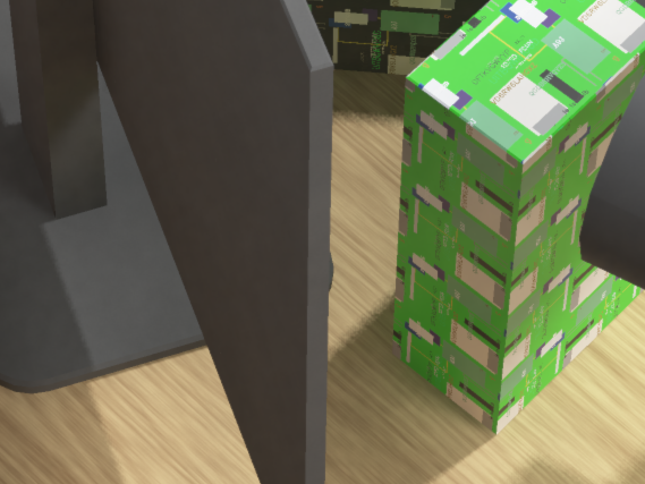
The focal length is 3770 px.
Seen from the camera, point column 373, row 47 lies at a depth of 1.79 meters.
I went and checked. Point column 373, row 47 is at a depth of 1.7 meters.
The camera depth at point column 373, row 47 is 1.7 meters.
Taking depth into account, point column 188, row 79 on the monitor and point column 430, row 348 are 0.27 meters apart.
